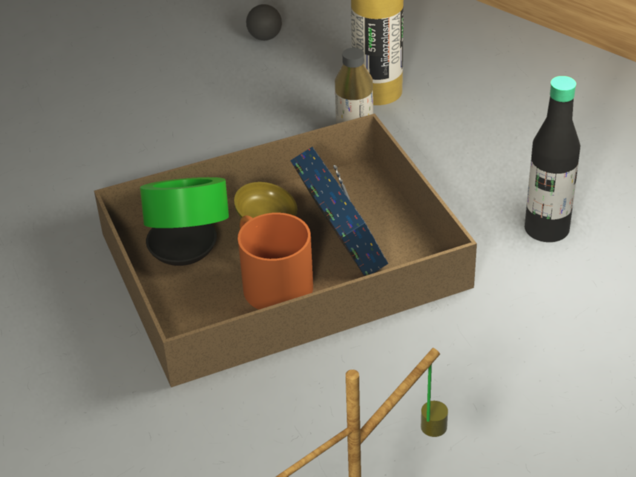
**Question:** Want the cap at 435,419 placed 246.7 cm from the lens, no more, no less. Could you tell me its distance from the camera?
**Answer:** ~118.8 cm.

